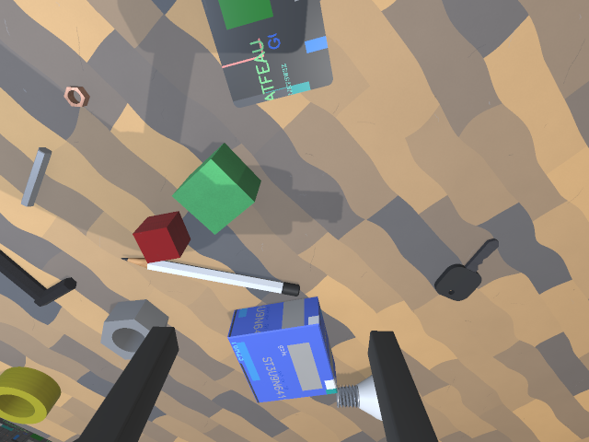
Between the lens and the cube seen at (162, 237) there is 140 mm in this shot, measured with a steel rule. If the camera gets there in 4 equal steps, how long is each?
That comes to 35 mm.

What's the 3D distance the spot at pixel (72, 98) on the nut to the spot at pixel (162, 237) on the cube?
63 mm

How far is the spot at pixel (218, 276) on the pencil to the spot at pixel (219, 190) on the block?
Straight line: 56 mm.

